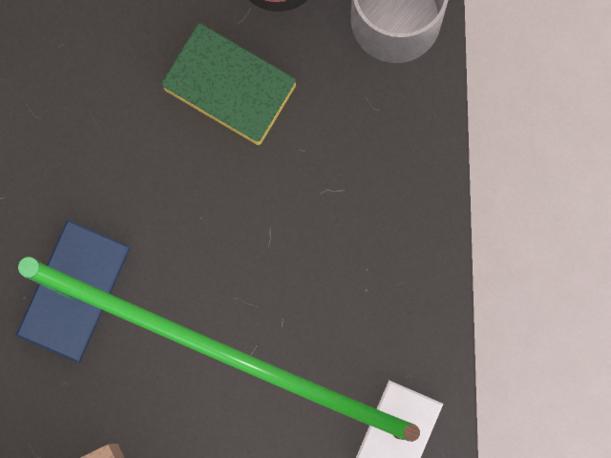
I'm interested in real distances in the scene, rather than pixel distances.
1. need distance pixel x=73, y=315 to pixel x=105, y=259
approx 0.06m
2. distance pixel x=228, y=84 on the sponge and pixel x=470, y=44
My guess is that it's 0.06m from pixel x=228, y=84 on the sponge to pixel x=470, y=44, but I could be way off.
About 1.01m, straight-line.
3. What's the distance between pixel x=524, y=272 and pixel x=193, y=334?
They're about 1.17m apart.
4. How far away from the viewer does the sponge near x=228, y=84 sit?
Approximately 1.69m.
